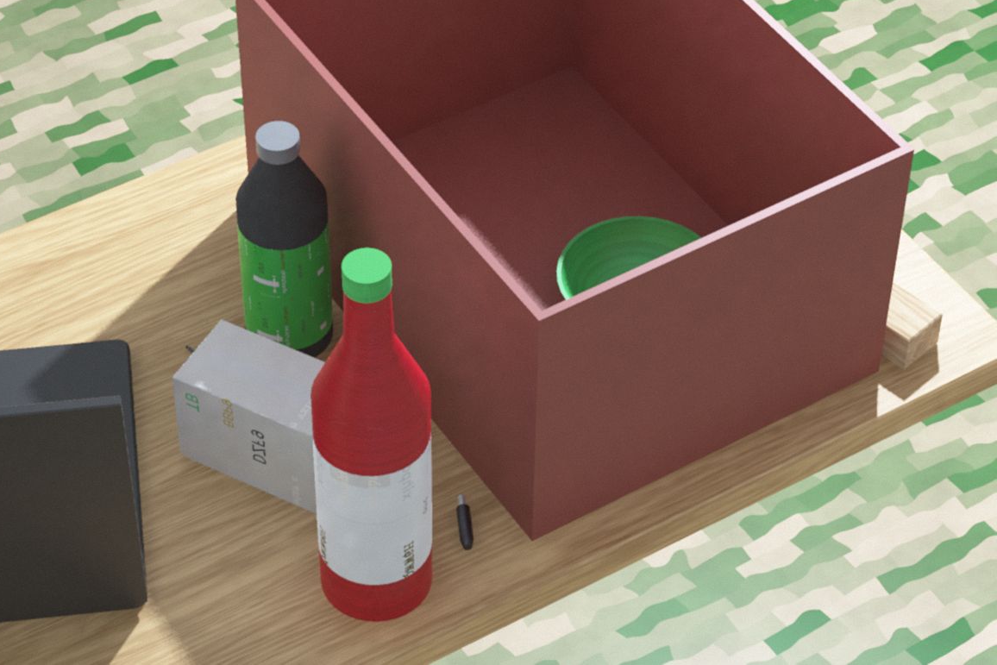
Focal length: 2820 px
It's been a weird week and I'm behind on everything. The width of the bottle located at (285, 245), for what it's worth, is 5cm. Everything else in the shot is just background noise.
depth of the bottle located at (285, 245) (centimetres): 156
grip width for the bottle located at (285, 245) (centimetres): 5
